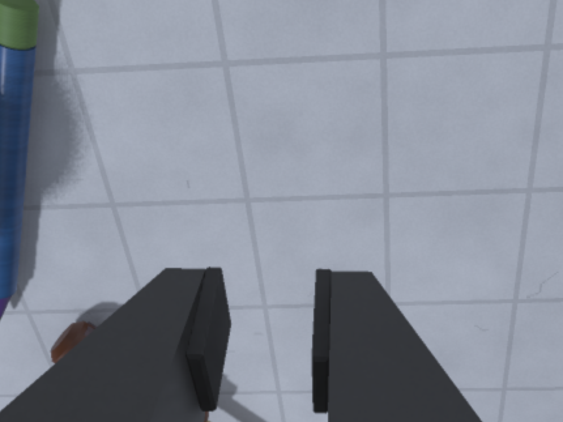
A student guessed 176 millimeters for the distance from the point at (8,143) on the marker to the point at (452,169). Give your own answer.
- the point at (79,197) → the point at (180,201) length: 37 millimeters
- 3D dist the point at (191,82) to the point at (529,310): 154 millimeters
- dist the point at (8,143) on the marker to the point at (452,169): 147 millimeters
